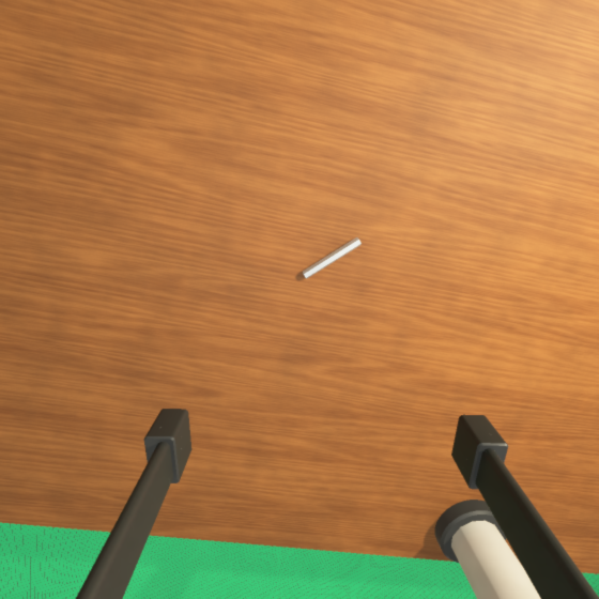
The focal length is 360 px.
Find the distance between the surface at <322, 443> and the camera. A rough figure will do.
about 43 cm
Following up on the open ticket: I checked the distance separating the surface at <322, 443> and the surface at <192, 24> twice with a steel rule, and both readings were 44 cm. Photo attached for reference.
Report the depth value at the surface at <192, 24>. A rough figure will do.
about 30 cm
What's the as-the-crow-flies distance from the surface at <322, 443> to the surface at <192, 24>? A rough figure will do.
44 cm
